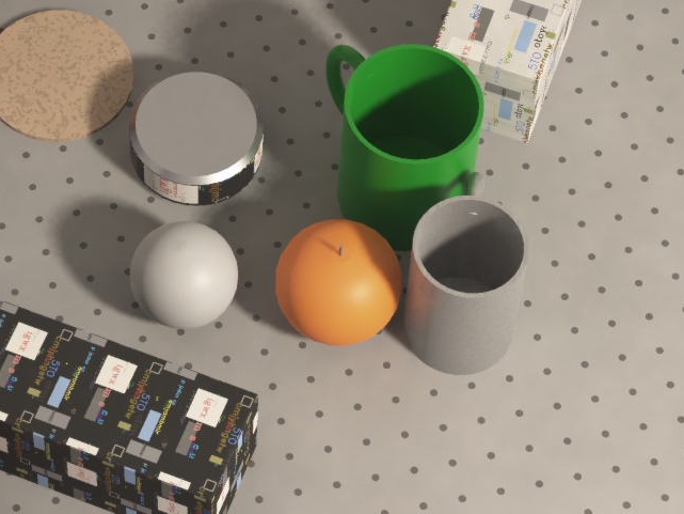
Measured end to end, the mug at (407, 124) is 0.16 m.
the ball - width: 0.08 m
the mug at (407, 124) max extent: 0.16 m
